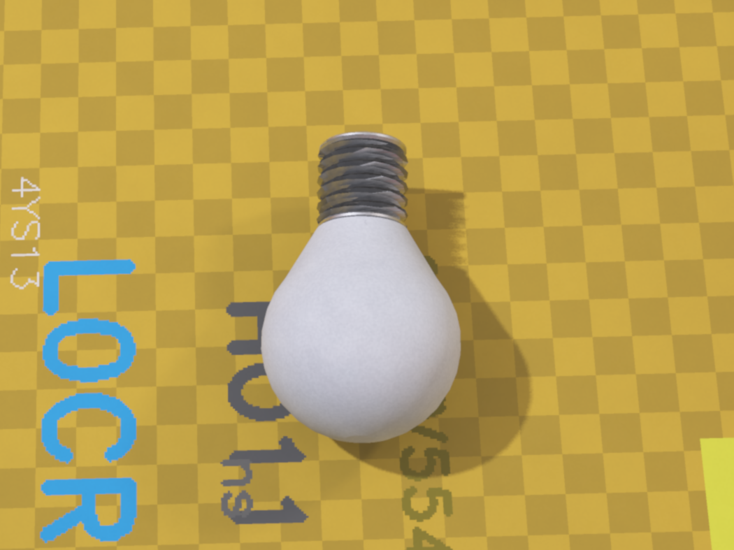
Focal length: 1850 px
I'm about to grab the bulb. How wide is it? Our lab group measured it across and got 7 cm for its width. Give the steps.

True size = 7.0 cm, as given
No estimate is needed, so the answer is 7.0 cm.
